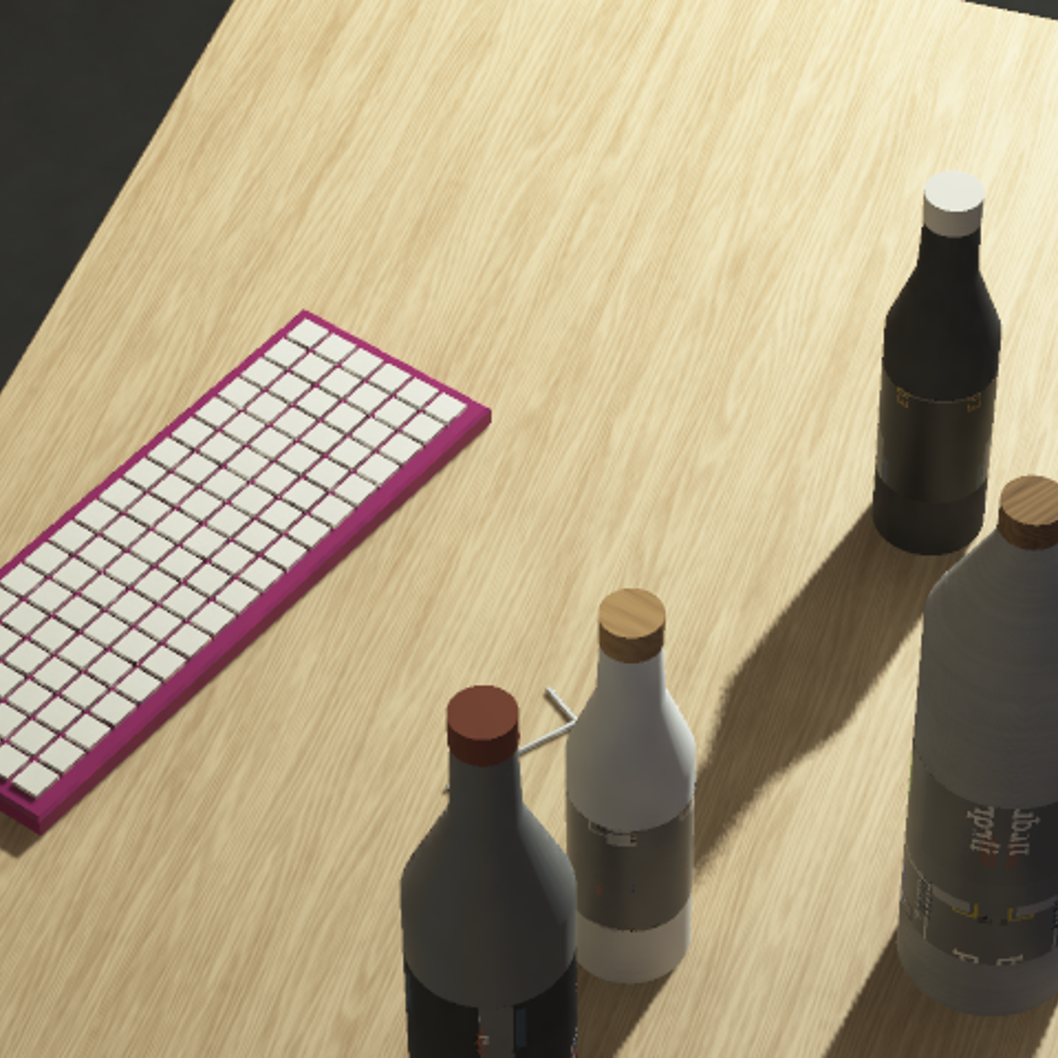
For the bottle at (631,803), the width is 0.06 m.
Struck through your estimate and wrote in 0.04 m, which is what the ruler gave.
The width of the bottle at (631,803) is 0.04 m.
